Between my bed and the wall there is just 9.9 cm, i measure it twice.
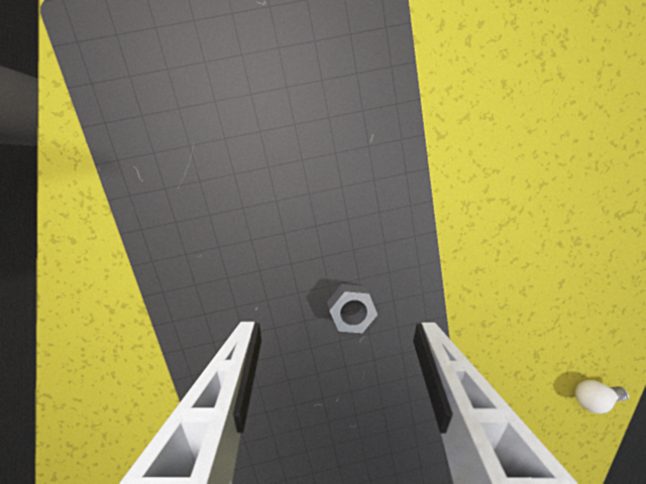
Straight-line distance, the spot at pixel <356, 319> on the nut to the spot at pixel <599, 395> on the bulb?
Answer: approx 22.3 cm
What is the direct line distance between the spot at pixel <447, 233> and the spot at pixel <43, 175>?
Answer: 29.2 cm
